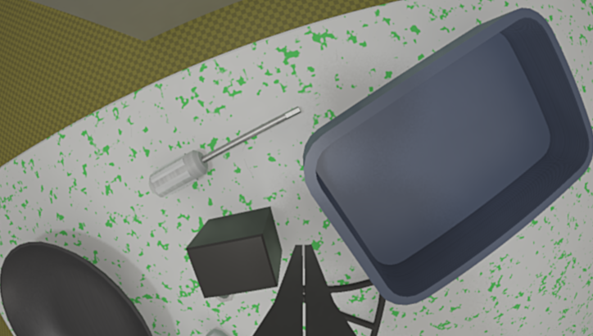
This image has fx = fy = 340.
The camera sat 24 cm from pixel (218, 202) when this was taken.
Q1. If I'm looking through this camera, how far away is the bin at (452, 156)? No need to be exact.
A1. 23 cm

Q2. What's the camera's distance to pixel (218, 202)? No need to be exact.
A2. 24 cm

